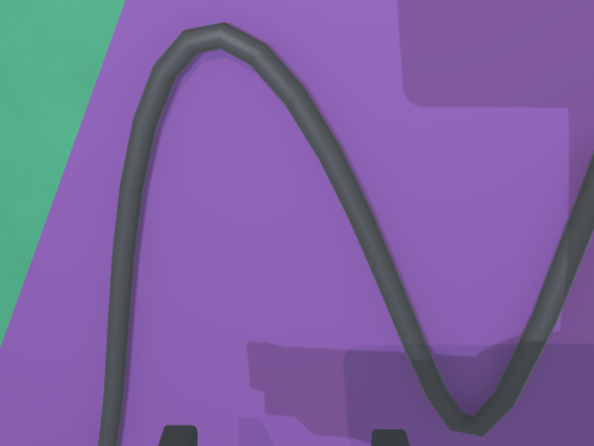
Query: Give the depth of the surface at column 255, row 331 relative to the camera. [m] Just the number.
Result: 0.209
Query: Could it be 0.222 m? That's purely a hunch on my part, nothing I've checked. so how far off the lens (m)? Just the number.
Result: 0.209
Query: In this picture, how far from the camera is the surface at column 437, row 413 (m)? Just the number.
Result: 0.208
